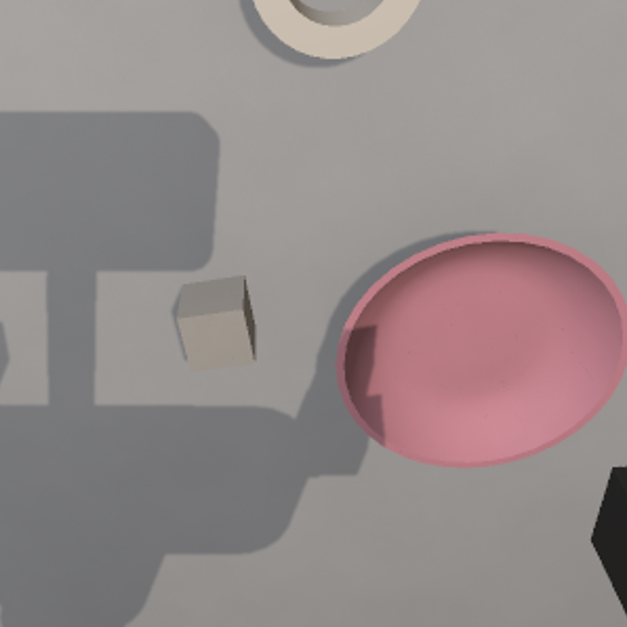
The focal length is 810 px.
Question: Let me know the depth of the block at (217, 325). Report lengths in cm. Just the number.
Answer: 28.3

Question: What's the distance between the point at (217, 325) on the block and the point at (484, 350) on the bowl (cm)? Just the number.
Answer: 10.6

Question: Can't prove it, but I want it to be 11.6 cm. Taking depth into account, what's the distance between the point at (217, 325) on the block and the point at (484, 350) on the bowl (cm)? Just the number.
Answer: 10.6

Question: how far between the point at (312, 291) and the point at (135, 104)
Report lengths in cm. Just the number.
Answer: 9.5

